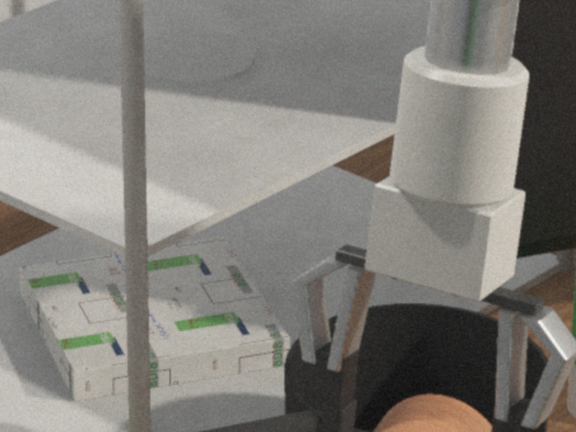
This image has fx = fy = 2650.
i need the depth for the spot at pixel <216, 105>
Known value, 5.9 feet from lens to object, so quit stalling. 5.9 feet
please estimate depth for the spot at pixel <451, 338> 5.8 feet
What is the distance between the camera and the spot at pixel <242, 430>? 5.3 feet
